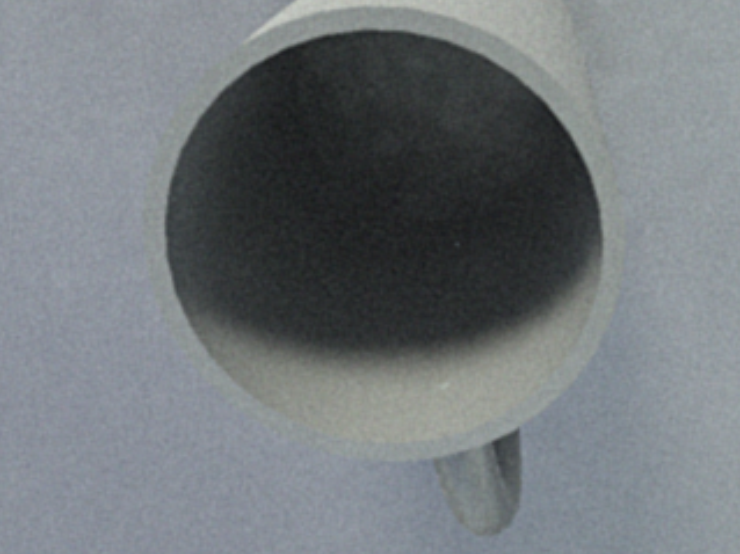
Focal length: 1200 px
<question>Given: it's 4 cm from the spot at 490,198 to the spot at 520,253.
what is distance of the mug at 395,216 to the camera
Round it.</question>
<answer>27 cm</answer>
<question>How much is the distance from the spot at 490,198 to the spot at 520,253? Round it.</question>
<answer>4 cm</answer>
